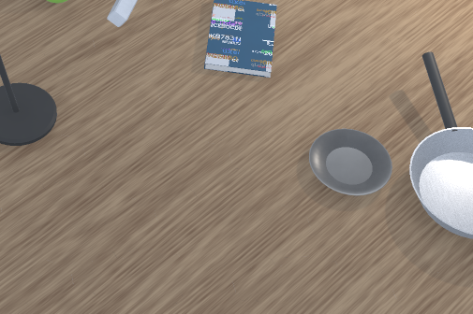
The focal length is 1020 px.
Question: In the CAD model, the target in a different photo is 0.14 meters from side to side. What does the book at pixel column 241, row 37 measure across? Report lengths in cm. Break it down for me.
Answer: Depth ≈ 203.7 cm
Opposite edges: (208, 32), (272, 41)
Apparent size = sqrt((272 - 208)^2 + (41 - 32)^2) = 65 px
Real size = depth * apparent size / focal length = 203.7 * 65 / 1020 = 13.0 cm
